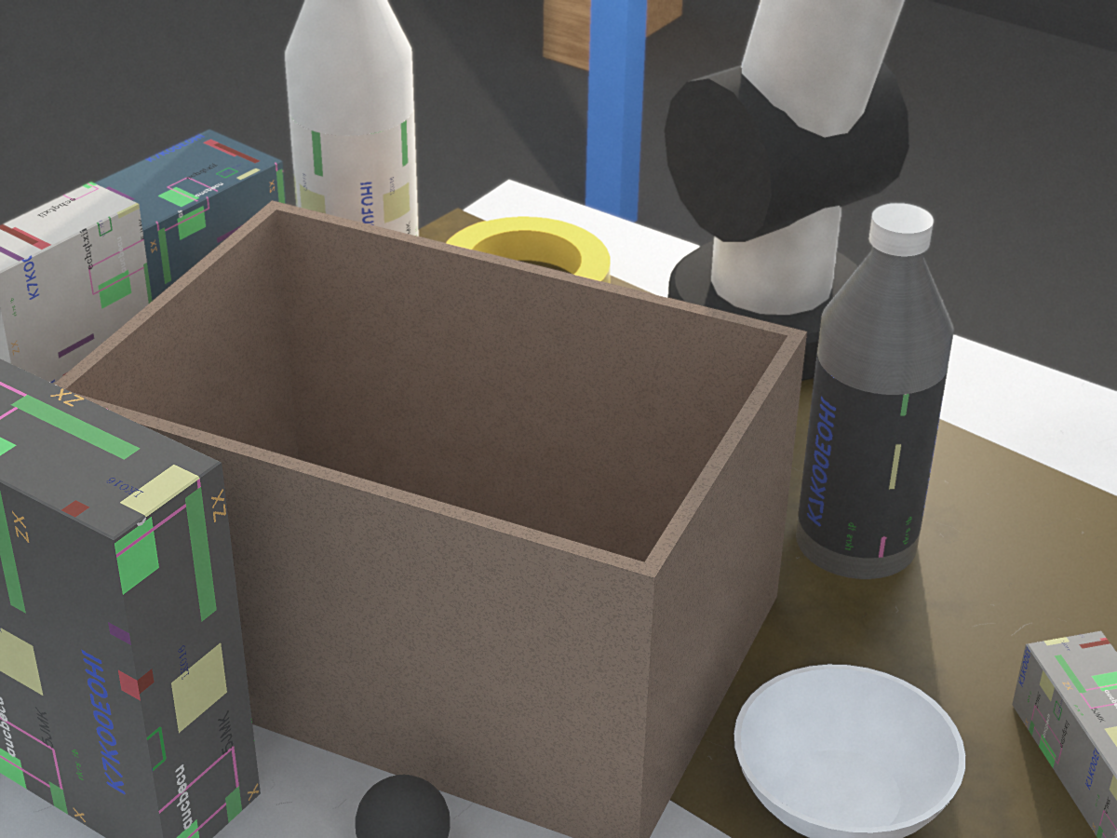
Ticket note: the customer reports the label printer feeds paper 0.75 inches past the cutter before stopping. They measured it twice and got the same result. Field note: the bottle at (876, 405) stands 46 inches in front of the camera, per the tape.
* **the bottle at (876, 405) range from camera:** 46 inches
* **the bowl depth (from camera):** 44 inches
